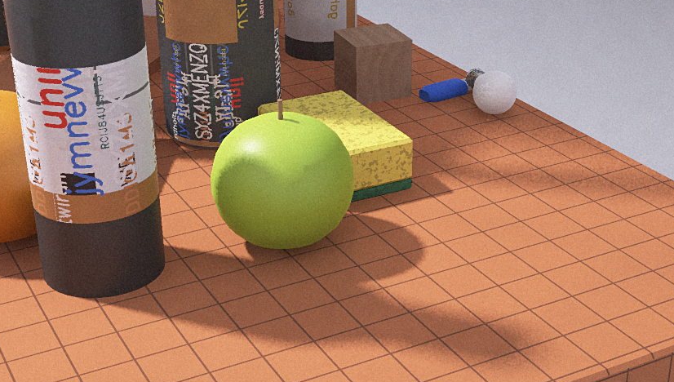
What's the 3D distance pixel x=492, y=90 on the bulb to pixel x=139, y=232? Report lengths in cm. Approximately 28.4 cm.
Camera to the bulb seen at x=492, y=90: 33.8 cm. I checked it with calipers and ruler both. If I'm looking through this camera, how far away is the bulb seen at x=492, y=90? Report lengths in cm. 33.8 cm.
